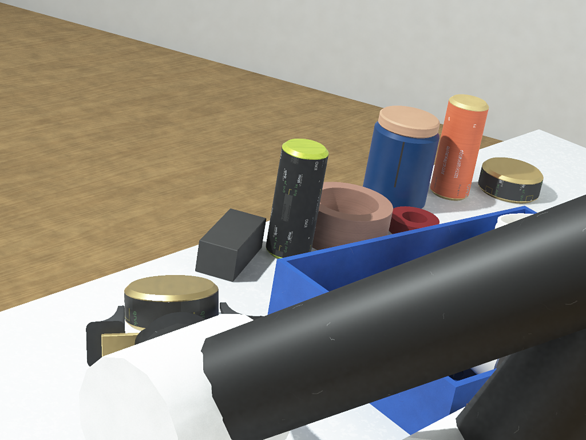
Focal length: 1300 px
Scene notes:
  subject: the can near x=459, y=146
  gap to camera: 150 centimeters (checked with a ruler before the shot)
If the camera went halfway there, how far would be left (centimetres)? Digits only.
75

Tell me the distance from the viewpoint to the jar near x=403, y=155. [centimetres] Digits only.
143.7

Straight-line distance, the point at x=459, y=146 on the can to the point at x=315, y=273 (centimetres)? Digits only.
37.1

